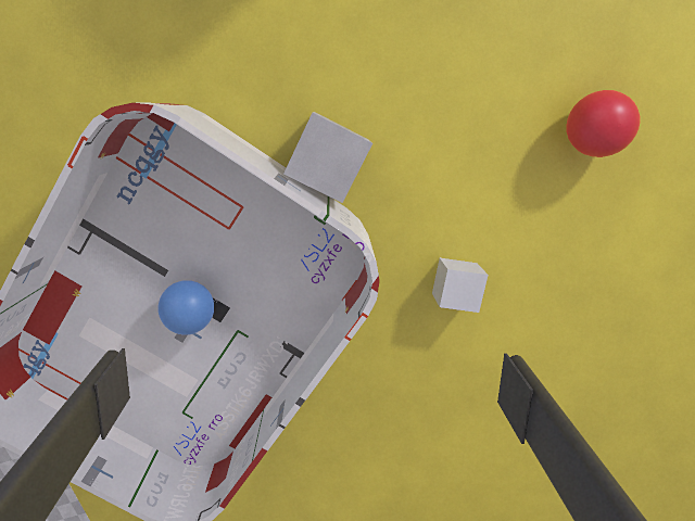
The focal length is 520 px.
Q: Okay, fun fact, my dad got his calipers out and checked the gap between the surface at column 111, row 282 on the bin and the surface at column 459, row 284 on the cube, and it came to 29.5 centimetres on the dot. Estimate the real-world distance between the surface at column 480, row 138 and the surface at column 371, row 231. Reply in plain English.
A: It comes to 11.4 centimetres.
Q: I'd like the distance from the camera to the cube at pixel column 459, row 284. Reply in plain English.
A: 42.2 centimetres.
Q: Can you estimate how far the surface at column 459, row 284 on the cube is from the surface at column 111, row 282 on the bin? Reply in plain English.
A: It comes to 29.5 centimetres.
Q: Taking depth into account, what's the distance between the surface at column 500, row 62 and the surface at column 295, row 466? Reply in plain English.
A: Straight line: 40.2 centimetres.
